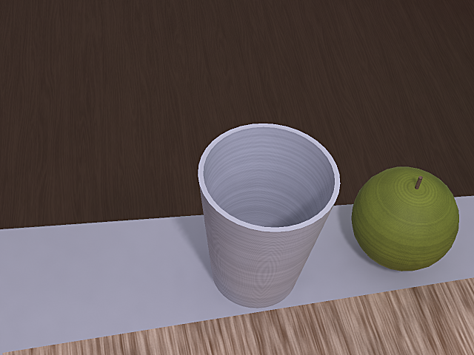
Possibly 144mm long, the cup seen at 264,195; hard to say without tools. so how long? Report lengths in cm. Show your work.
Distance ≈ 47.0 cm
Endpoints: (216, 285), (293, 129)
Apparent size = √((293 - 216)² + (285 - 129)²) = 174 px
Focal length ≈ 760 px
True size = distance × apparent size / focal length = 47.0 × 174 / 760 = 10.8 cm
